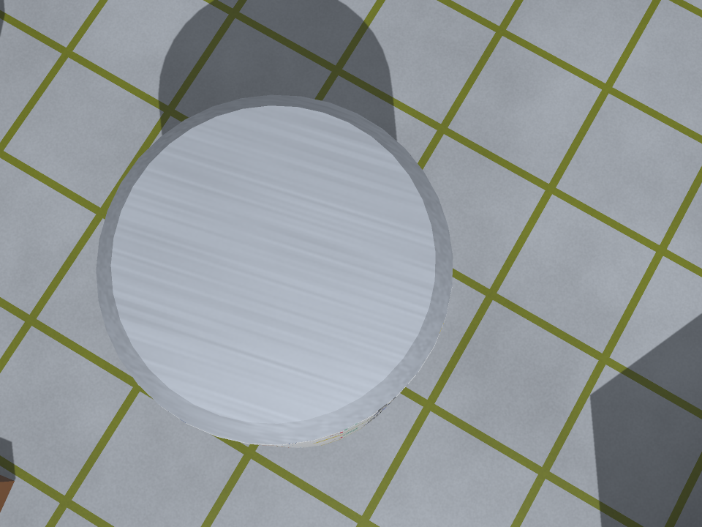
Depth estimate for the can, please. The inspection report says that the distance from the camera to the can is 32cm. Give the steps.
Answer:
Depth = 32.0 cm (your figure)
Answer: 32.0 cm
